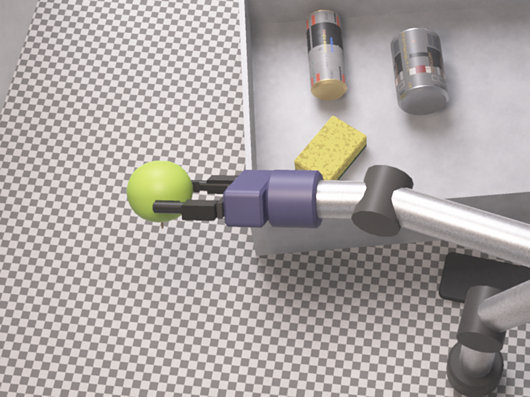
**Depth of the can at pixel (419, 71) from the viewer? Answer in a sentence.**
The distance between the lens and the can at pixel (419, 71) is 165 centimetres.

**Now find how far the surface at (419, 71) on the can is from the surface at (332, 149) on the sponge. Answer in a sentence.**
From the surface at (332, 149) on the sponge to the surface at (419, 71) on the can it is 17 centimetres.

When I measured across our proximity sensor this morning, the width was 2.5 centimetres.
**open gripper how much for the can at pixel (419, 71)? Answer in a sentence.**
The can at pixel (419, 71) measures 7 centimetres across.

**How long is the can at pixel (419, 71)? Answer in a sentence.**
The longest visible dimension of the can at pixel (419, 71) is 13 centimetres.

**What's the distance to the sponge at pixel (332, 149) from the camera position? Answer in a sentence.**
The sponge at pixel (332, 149) has a depth from the camera of 164 centimetres.

